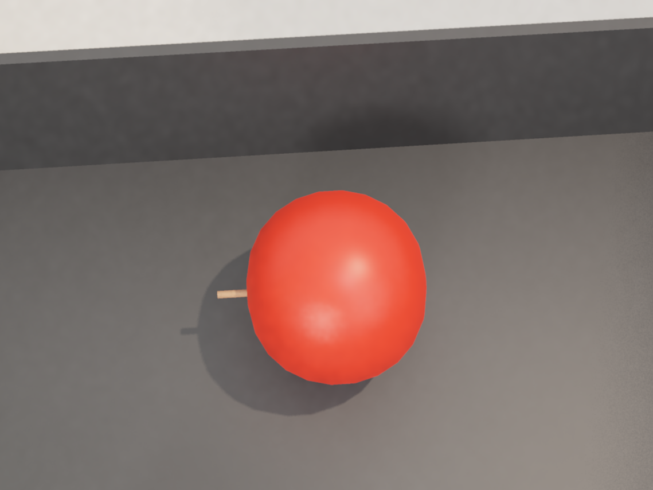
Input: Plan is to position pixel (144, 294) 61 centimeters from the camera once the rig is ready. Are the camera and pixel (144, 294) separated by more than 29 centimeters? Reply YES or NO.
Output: YES
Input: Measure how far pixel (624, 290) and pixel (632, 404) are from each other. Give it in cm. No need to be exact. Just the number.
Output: 4
